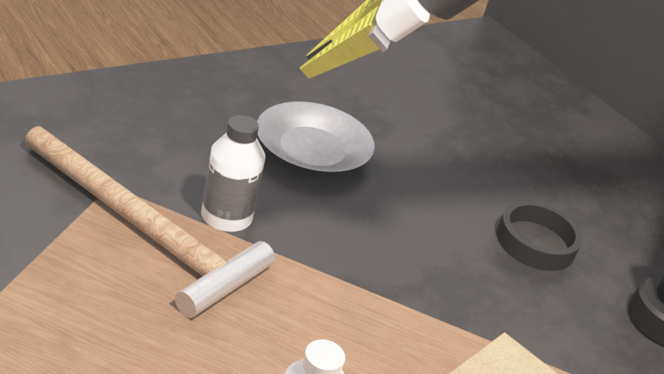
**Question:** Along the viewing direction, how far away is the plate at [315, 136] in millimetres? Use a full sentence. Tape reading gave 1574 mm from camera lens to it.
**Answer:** The distance from the camera to the plate at [315, 136] is 1574 mm.

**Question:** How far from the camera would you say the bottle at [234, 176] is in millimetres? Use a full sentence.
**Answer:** The distance between the lens and the bottle at [234, 176] is 1286 mm.

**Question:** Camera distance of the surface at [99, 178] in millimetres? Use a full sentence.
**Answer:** The range from the camera to the surface at [99, 178] is 1322 mm.

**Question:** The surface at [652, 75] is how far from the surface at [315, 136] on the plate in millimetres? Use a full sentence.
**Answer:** The direct distance between the surface at [315, 136] on the plate and the surface at [652, 75] works out to 692 mm.

